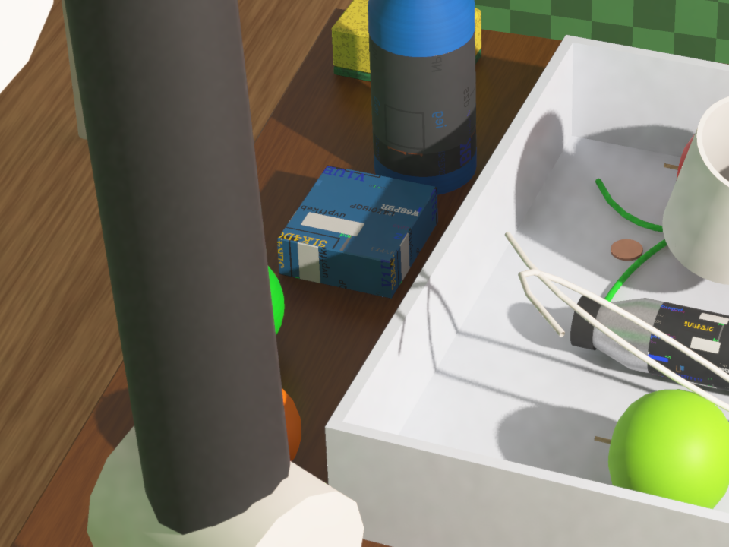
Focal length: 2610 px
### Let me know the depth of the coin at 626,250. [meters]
1.6

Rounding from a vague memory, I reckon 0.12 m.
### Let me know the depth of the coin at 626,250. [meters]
1.6

